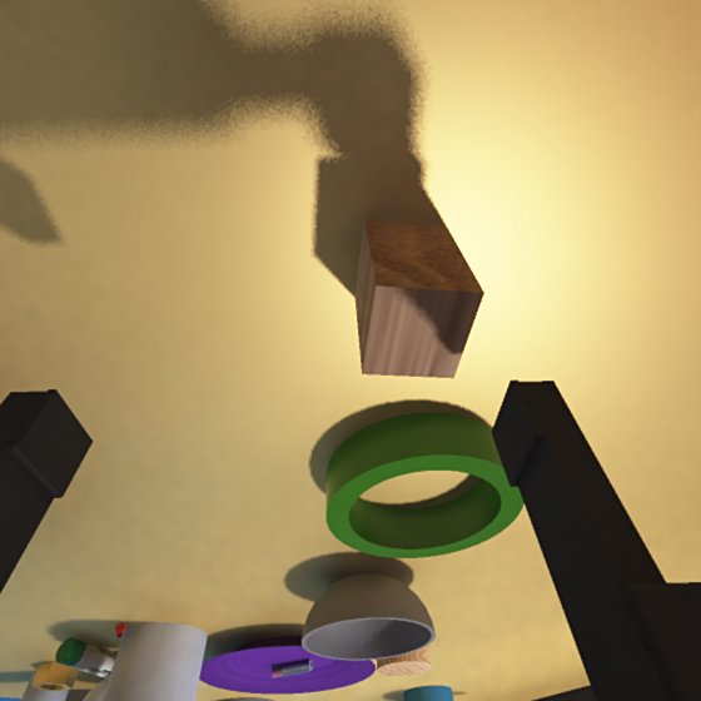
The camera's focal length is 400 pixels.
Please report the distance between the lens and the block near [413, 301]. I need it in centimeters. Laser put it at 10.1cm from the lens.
10.1cm
